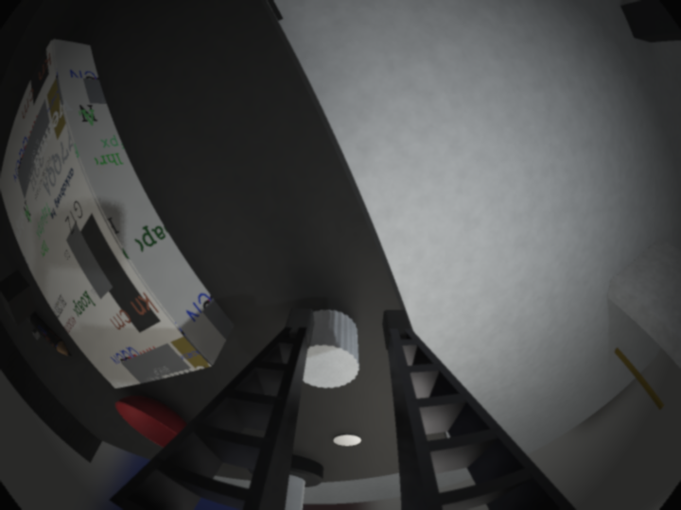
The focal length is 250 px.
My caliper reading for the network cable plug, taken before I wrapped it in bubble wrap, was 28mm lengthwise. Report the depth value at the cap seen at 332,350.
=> 105mm
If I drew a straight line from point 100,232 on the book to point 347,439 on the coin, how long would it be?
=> 235mm
